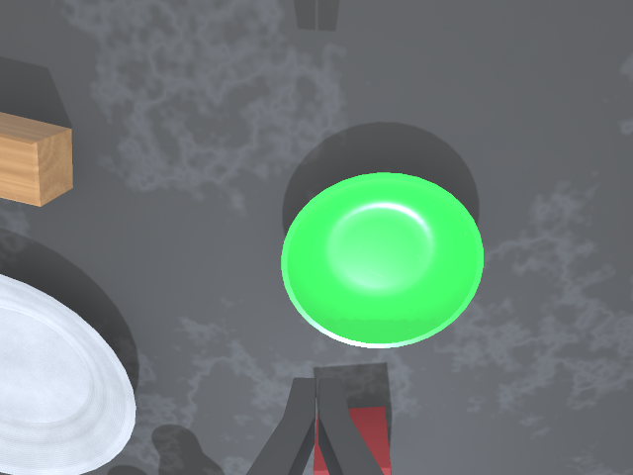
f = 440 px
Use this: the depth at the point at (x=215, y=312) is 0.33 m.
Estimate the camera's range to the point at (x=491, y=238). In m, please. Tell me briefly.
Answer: 0.29 m.
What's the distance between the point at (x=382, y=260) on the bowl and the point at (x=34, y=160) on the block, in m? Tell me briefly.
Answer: 0.22 m
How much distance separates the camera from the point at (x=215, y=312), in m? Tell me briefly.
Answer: 0.33 m.
